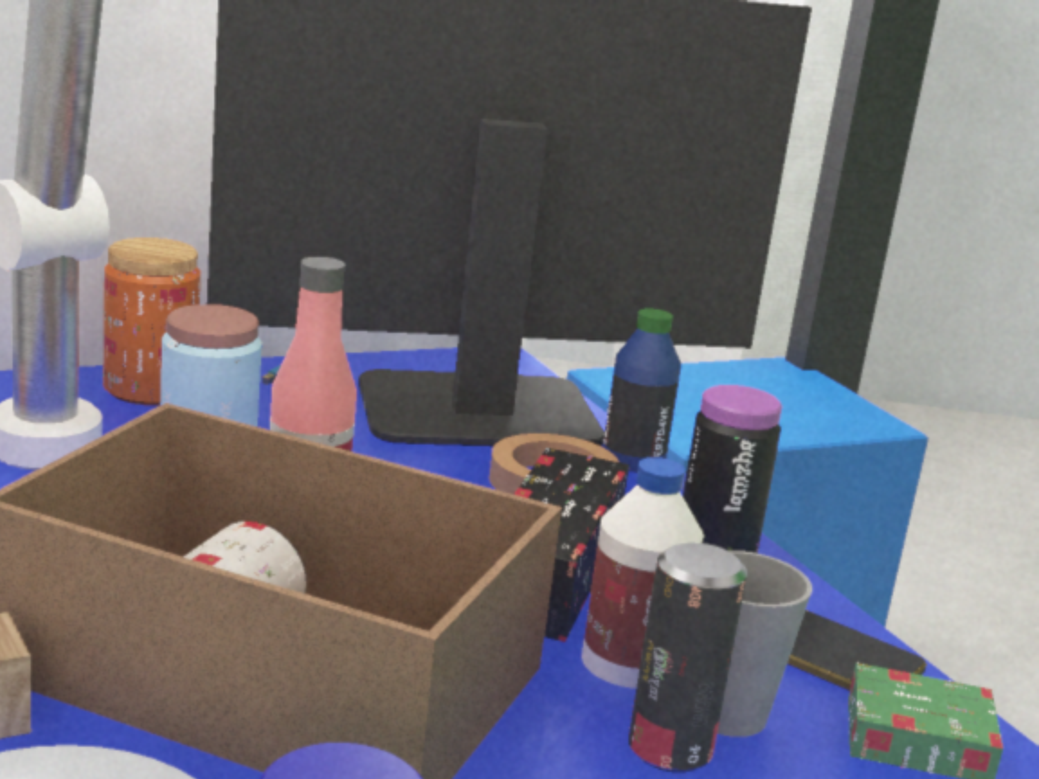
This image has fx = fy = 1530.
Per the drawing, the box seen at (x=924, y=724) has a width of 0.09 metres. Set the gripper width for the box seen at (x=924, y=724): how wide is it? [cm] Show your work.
Physical size = 9.0 cm (given)
Answer: 9.0 cm
